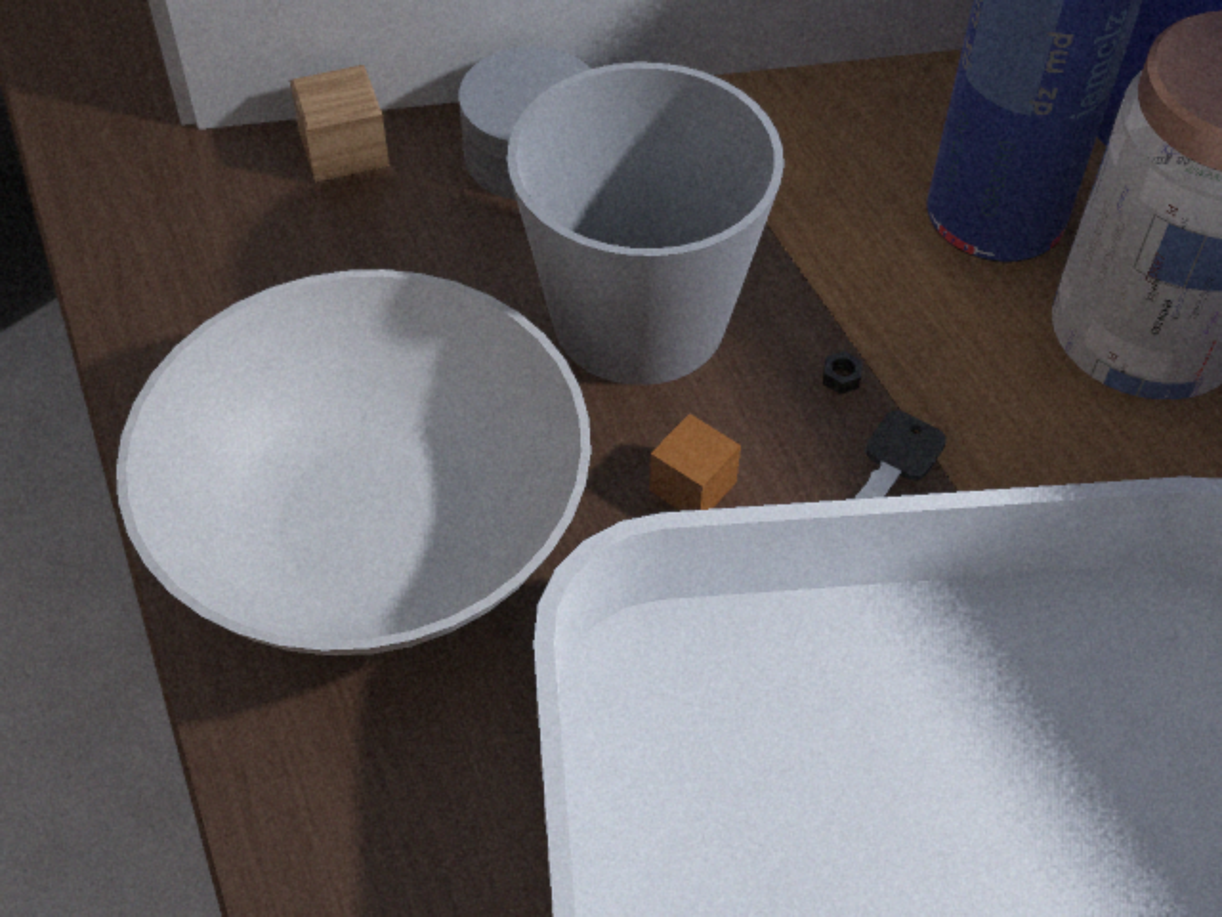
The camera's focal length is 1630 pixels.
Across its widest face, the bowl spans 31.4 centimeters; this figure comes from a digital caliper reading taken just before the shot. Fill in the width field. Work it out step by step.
Actual size = 31.4 cm (from the question)
There's nothing to calculate: the width is 31.4 cm.
